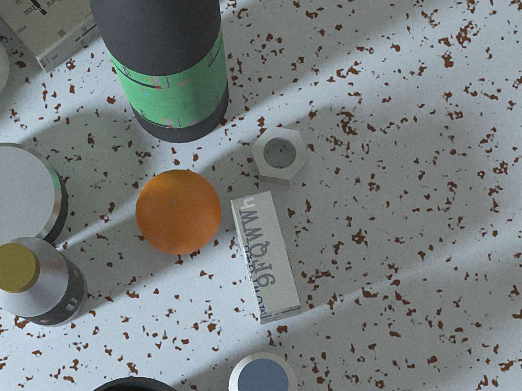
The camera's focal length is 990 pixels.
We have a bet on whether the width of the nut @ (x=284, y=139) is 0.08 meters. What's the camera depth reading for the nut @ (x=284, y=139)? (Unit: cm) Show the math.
Physical size ~ 4.4 cm
Opposite edges: (250, 151), (308, 160)
Apparent size = sqrt((308 - 250)**2 + (160 - 151)**2) = 59 px
Depth = focal length * physical size / apparent size = 990 * 4.4 / 59 = 73.8 cm
